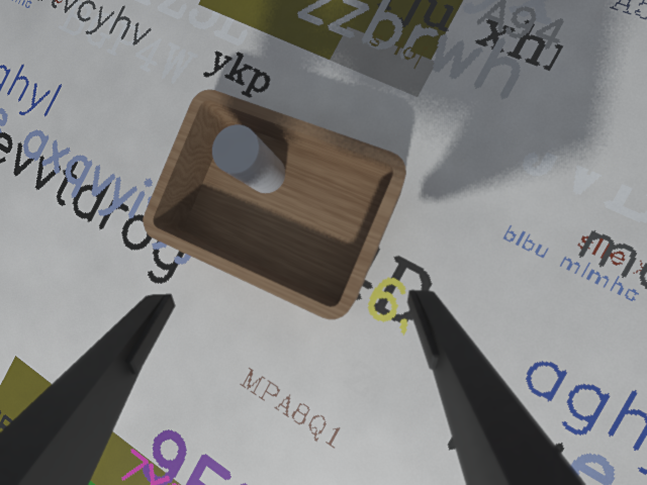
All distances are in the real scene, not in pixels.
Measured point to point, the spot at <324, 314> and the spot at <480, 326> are 7.1 cm apart.
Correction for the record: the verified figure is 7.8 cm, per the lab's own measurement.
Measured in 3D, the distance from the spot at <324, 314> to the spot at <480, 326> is 7.8 cm.
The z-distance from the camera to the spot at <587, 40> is 15.6 cm.
